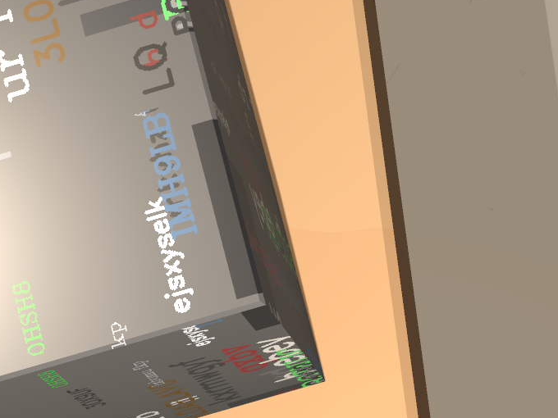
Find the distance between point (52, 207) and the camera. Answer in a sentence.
Seen from the camera, point (52, 207) lies at a depth of 642 millimeters.

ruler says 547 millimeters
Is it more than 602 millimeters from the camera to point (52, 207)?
no

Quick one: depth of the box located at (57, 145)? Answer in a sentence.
The distance between the lens and the box located at (57, 145) is 549 millimeters.

